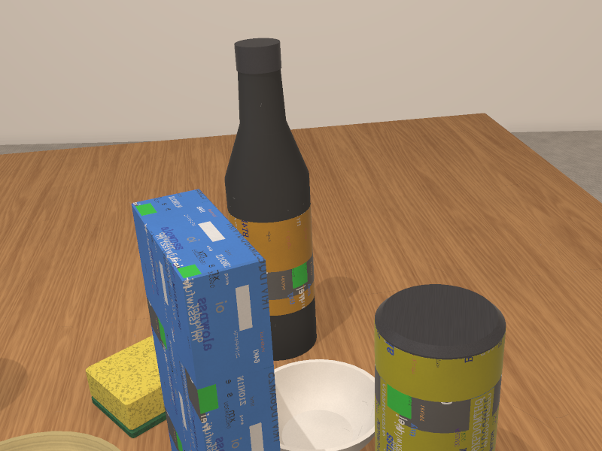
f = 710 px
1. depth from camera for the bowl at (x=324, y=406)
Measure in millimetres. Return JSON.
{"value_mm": 480}
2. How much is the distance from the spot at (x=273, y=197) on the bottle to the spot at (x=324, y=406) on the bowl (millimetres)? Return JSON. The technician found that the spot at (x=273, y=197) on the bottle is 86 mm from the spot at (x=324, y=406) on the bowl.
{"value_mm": 86}
